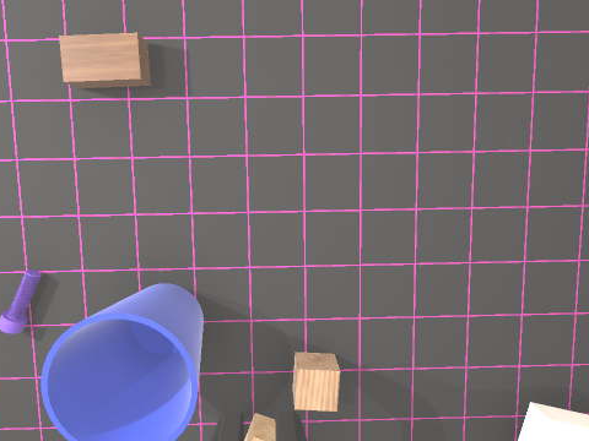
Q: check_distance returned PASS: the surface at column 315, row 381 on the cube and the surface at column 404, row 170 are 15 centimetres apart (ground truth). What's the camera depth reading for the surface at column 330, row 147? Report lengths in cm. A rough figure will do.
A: Depth: 30 centimetres.
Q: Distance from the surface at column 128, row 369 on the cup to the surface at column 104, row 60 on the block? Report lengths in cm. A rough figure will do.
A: Straight line: 19 centimetres.
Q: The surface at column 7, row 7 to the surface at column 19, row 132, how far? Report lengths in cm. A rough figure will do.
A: I get 8 centimetres.
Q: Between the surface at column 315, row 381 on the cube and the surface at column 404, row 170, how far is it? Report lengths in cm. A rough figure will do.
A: I get 15 centimetres.
